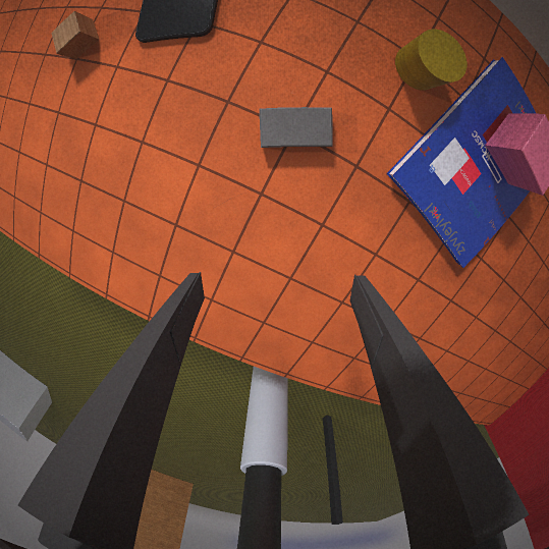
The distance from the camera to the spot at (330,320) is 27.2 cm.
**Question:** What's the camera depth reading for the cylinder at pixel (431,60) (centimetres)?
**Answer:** approx. 12.2 centimetres

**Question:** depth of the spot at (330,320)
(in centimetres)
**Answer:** 27.2 centimetres

